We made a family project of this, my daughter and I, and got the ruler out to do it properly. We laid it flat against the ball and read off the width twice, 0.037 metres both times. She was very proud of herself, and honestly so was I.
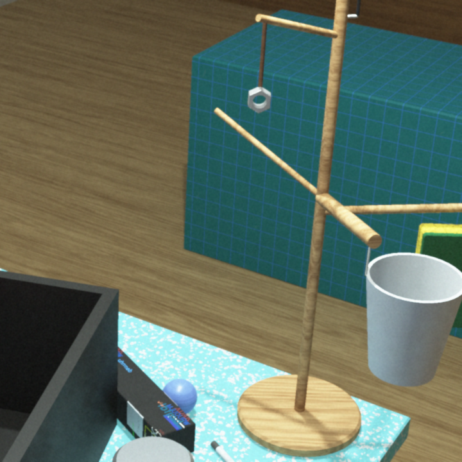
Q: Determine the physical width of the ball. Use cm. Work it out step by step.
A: Actual span = 3.7 cm (from the question)
So the width is 3.7 cm.
